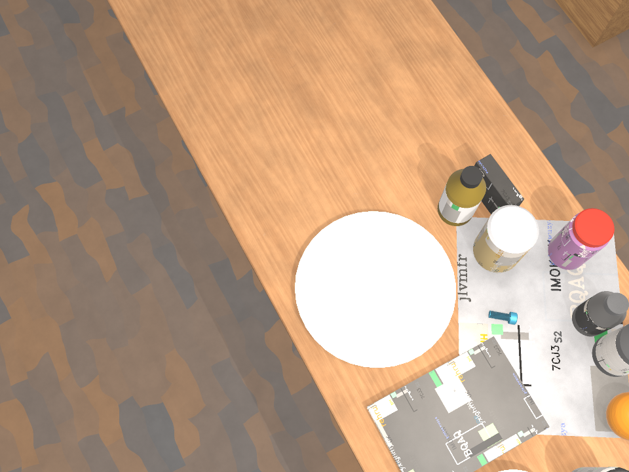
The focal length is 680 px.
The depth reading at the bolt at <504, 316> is 102.3 cm.
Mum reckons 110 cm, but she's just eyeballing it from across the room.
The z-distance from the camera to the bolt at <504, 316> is 102.3 cm.
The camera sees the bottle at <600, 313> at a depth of 94.7 cm.
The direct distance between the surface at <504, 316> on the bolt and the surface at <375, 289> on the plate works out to 19.9 cm.
